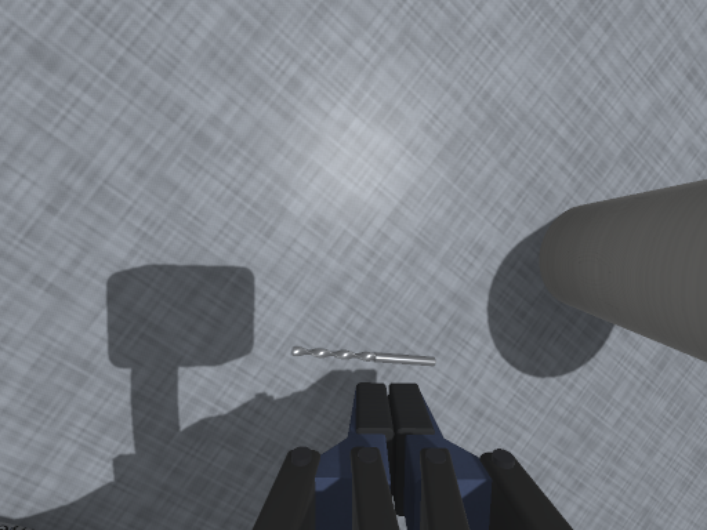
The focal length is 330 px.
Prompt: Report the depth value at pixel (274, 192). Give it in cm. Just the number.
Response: 12.6

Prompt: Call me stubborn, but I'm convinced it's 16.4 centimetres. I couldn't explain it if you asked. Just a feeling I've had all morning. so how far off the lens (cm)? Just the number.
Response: 12.6

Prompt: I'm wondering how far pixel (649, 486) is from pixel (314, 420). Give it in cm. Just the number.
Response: 19

